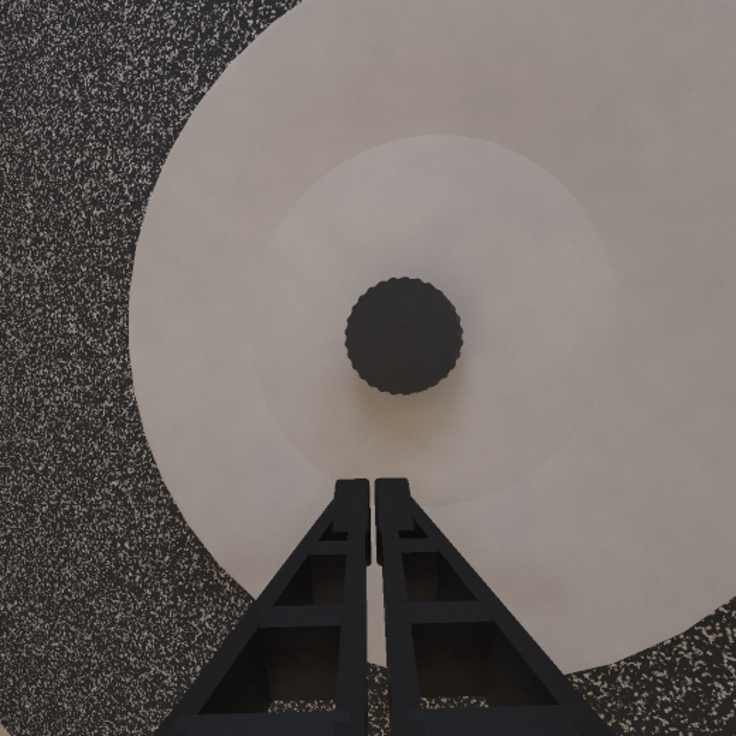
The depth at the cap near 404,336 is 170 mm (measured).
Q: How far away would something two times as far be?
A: 340 mm
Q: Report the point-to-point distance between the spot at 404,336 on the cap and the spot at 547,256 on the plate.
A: roughly 69 mm
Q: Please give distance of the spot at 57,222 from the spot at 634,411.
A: roughly 366 mm
